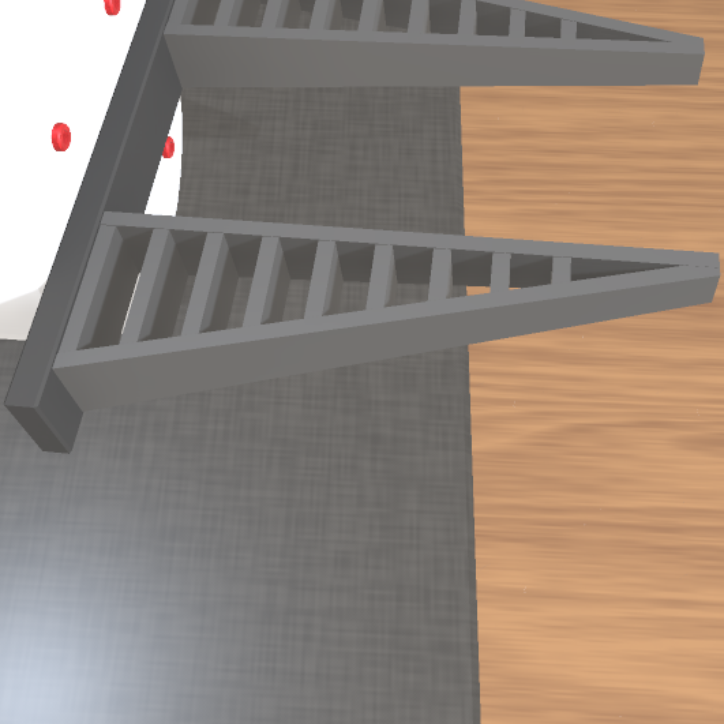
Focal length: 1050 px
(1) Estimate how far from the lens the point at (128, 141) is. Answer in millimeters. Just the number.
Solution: 194
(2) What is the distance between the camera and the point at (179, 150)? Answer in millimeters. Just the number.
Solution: 241
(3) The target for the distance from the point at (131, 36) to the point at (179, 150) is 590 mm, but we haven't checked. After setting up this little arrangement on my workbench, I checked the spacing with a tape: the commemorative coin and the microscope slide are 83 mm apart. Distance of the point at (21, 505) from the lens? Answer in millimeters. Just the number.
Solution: 248
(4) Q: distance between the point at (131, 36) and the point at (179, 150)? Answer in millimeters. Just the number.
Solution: 39
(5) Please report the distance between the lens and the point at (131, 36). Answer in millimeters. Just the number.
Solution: 206
